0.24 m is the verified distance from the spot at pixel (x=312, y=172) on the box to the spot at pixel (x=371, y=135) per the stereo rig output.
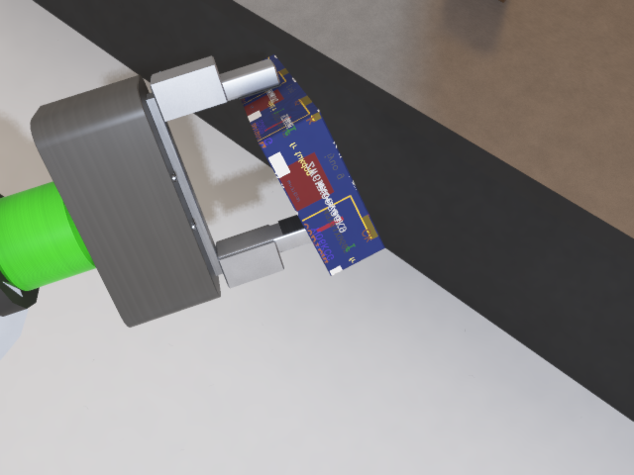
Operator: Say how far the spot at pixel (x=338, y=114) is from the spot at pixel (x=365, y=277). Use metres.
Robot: 0.18 m
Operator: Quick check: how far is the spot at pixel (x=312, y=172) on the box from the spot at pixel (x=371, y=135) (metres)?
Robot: 0.24 m
